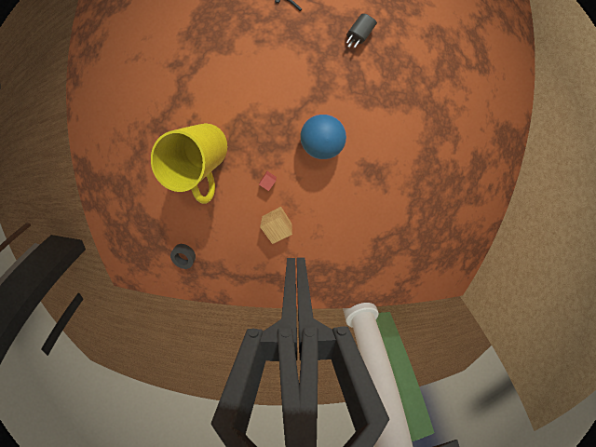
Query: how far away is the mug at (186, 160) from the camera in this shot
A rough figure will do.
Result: 0.33 meters
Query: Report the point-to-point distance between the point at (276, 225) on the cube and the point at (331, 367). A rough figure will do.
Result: 2.64 meters
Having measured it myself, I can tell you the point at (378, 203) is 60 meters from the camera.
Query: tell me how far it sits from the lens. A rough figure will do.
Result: Roughly 0.4 meters. The 60 meters figure must have the wrong number or unit.
